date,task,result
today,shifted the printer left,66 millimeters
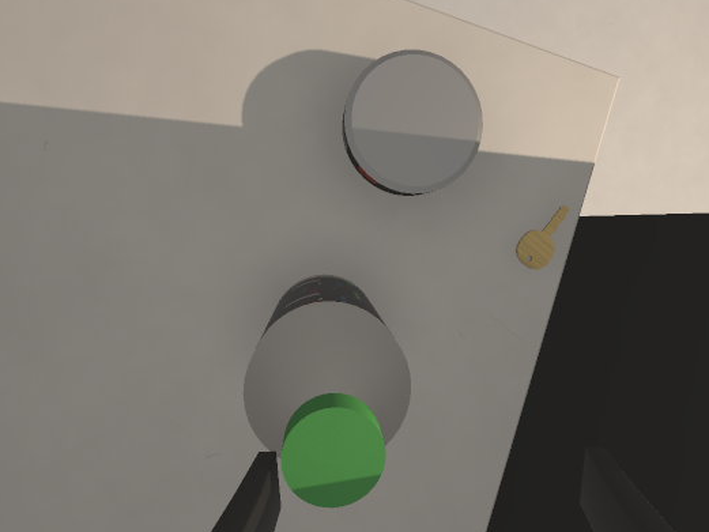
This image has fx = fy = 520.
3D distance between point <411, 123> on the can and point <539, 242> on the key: 125 millimeters.
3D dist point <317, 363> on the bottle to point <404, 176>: 162 millimeters.
